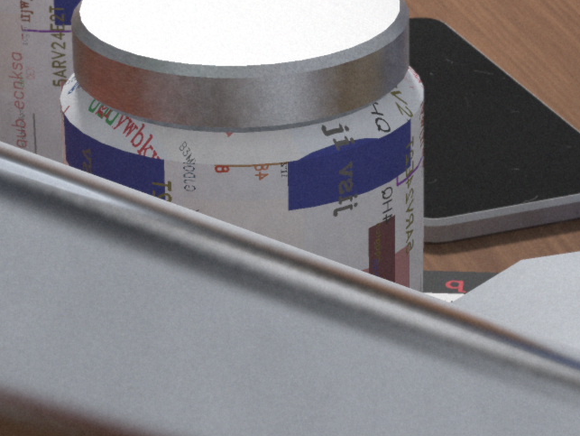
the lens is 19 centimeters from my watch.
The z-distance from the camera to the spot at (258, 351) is 48 centimeters.
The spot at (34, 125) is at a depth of 82 centimeters.
